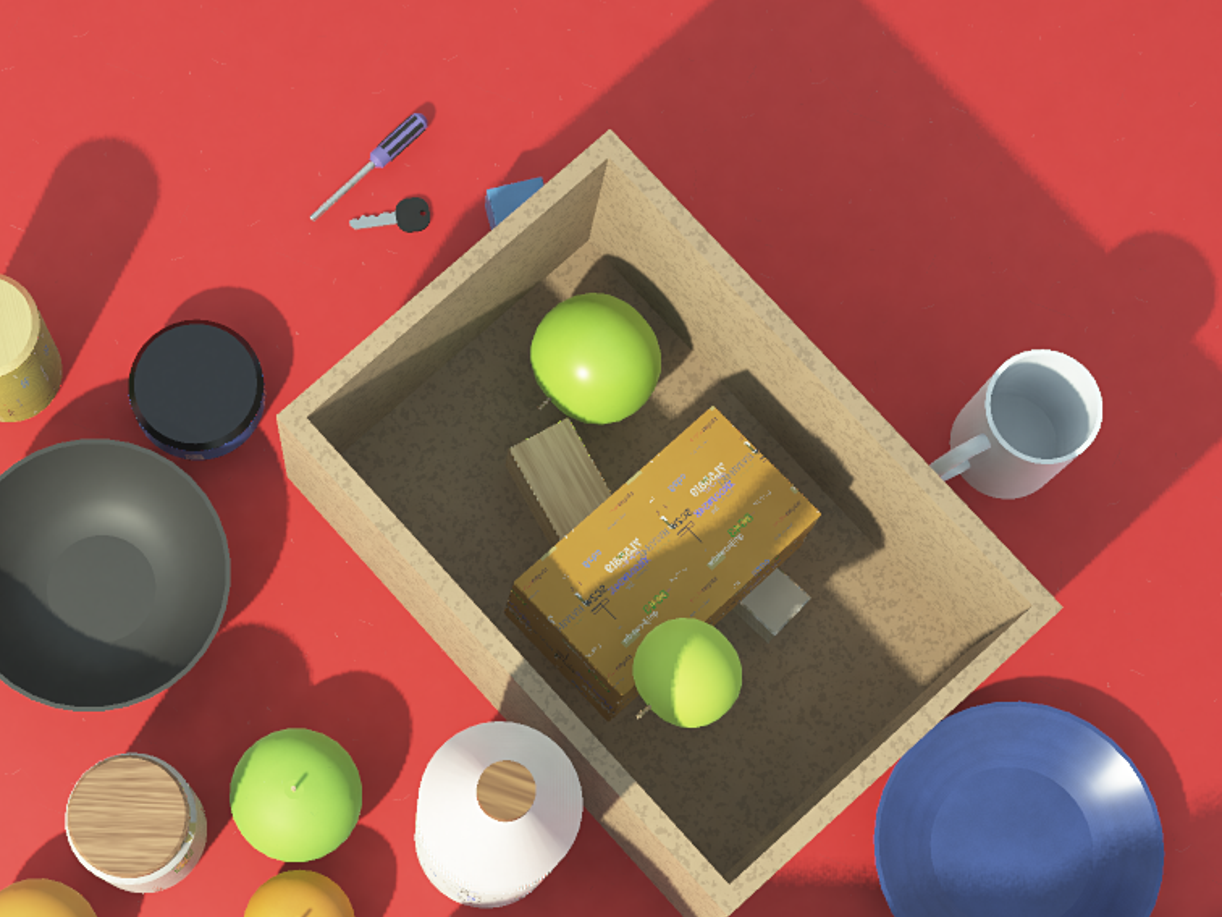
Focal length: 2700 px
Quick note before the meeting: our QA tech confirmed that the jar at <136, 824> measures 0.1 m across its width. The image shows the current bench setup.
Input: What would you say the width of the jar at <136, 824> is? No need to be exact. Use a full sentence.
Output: For the jar at <136, 824>, the width is 0.1 m.
